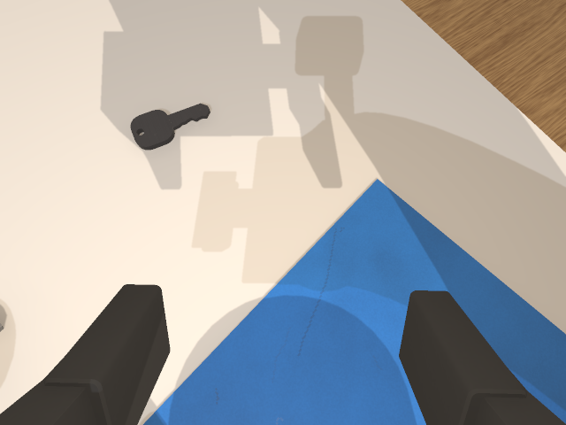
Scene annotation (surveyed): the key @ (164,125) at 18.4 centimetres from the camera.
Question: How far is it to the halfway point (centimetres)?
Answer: 9.2 cm.

